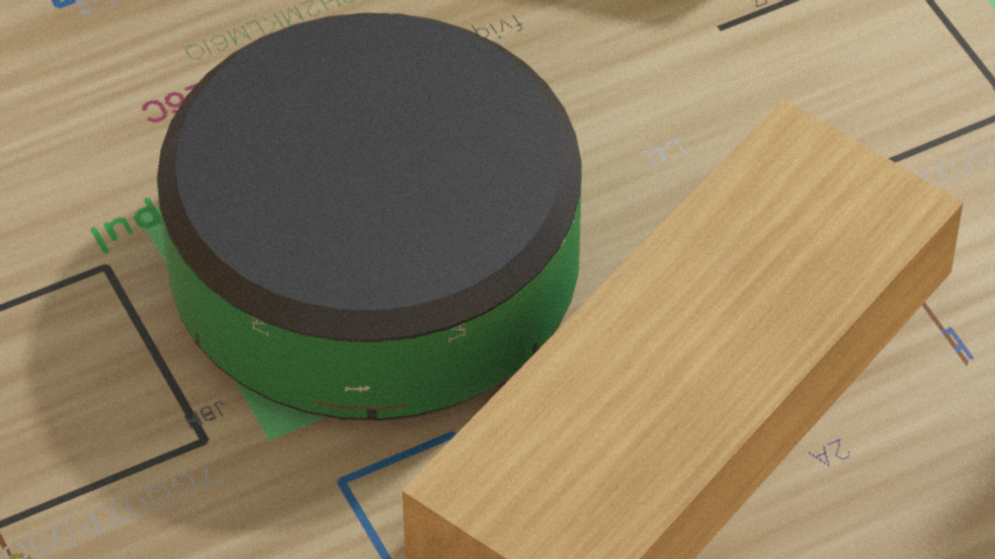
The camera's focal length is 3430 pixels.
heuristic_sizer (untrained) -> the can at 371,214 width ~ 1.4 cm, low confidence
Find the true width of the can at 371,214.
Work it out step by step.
Depth ≈ 68.0 cm
Edges: (160, 216), (580, 216)
Apparent span = 580 − 160 = 420 px
True span = depth × apparent span / focal length = 68.0 × 420 / 3430 = 8.3 cm
